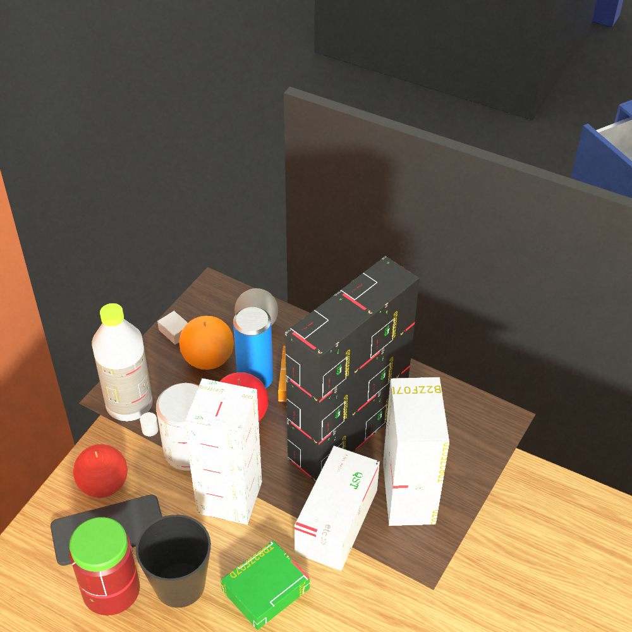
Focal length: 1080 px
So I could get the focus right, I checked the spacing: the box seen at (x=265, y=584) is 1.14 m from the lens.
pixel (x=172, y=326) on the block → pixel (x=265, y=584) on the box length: 0.39 m
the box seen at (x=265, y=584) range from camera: 1.14 m
